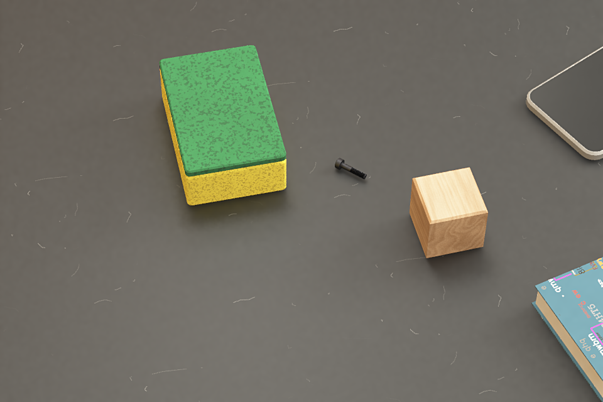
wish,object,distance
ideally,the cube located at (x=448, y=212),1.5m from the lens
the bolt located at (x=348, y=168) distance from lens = 1.182m.
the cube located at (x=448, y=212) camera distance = 1.115m.
